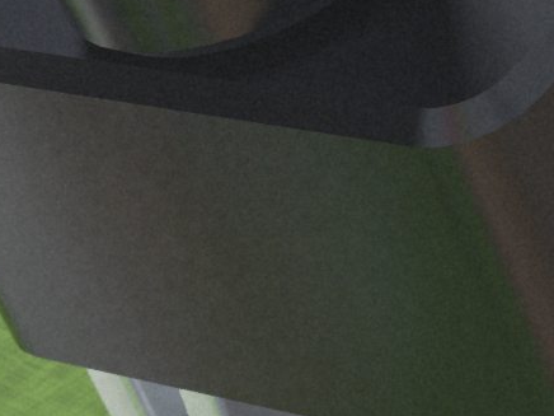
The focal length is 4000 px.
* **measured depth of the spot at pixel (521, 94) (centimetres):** 41.7
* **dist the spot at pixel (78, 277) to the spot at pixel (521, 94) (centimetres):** 8.3
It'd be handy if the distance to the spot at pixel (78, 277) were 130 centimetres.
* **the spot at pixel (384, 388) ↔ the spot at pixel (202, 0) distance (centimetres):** 5.1
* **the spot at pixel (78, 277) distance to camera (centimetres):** 48
